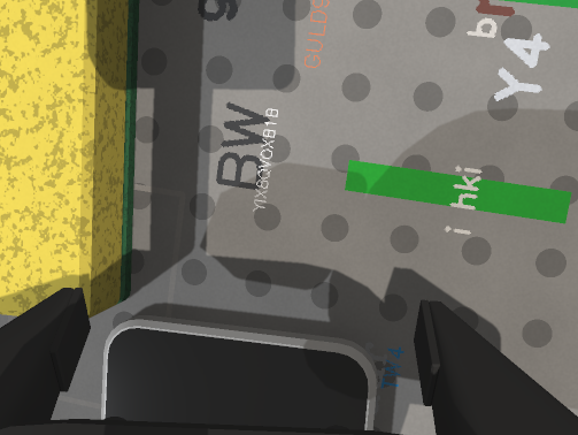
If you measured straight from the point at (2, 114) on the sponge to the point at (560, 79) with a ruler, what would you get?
13.1 centimeters
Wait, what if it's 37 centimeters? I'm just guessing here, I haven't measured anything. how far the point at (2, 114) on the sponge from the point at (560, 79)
13.1 centimeters
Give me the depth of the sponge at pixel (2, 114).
16.3 centimeters
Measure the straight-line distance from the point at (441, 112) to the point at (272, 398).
8.3 centimeters
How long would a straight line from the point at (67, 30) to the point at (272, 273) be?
7.7 centimeters
